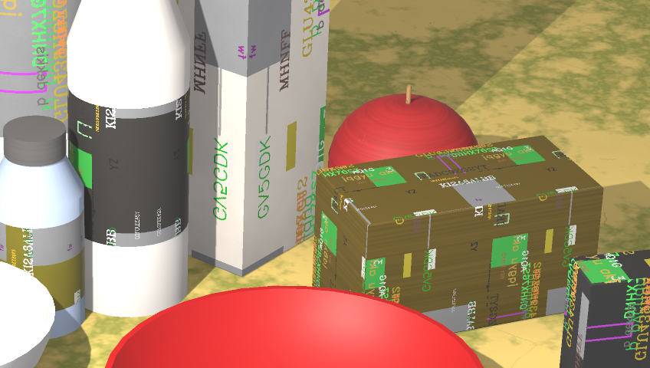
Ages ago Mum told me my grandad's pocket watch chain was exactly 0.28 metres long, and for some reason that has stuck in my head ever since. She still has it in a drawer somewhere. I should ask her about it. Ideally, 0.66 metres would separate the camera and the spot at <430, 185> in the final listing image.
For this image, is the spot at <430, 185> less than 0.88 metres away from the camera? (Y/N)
N.
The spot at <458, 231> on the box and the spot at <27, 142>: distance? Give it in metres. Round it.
0.21 metres.
